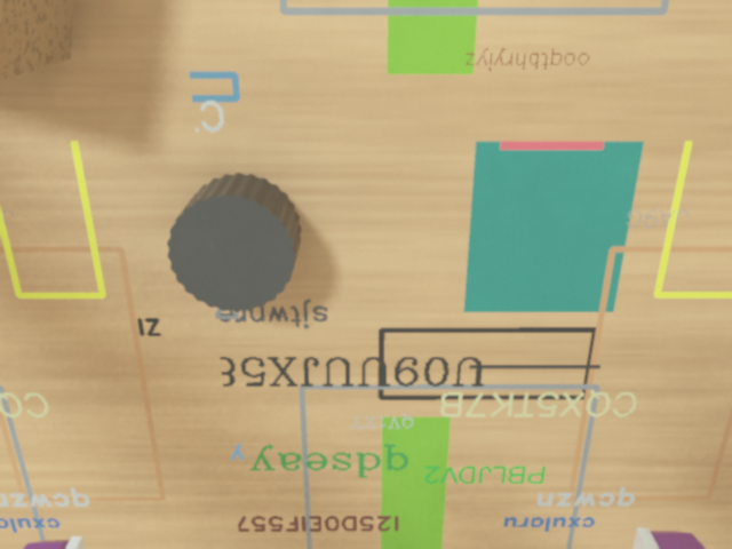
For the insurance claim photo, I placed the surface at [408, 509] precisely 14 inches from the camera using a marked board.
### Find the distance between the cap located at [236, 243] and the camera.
approximately 10.2 inches

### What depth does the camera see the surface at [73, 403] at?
approximately 12.8 inches

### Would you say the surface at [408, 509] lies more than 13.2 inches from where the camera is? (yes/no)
yes

